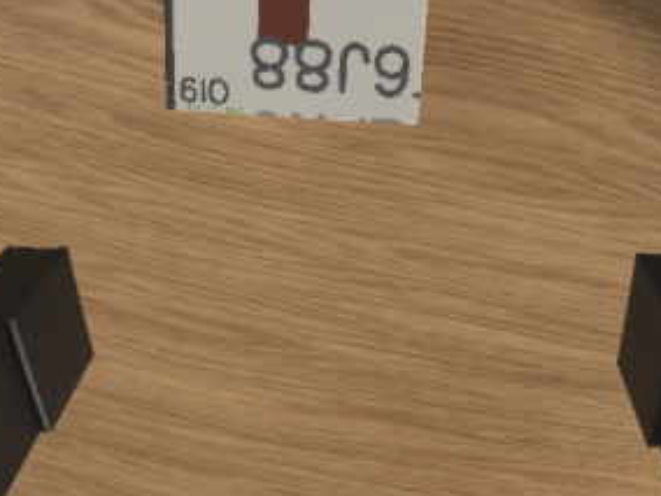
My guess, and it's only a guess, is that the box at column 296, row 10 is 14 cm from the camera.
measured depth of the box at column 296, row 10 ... 17 cm.
